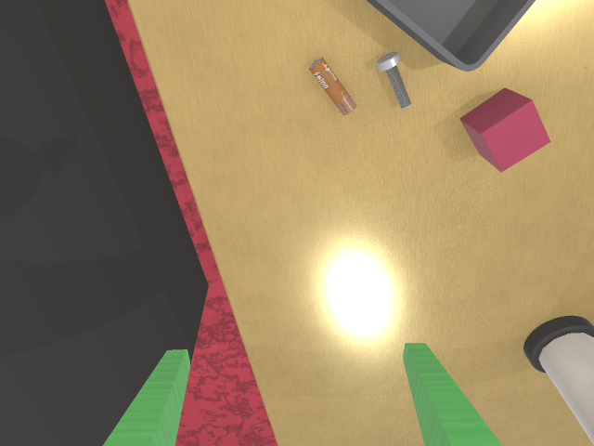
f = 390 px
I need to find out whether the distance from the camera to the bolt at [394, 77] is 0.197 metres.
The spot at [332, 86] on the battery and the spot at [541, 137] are 0.178 metres apart.
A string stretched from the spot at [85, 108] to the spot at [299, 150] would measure 0.561 metres.
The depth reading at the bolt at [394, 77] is 0.328 metres.
